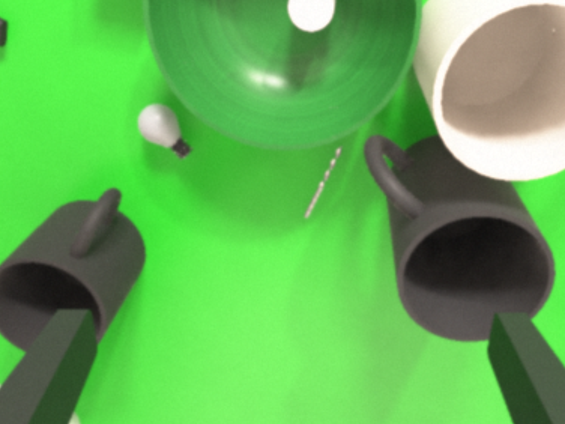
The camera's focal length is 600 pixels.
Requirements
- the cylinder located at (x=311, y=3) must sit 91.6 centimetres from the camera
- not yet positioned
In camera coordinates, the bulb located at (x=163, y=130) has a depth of 37.3 centimetres.
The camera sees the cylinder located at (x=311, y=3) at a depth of 31.1 centimetres.
